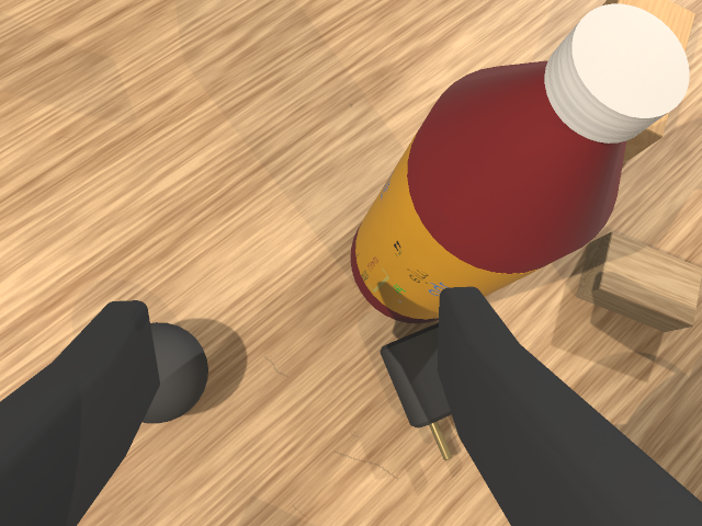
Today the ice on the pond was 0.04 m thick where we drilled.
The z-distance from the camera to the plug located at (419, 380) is 0.28 m.
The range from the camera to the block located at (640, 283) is 0.31 m.
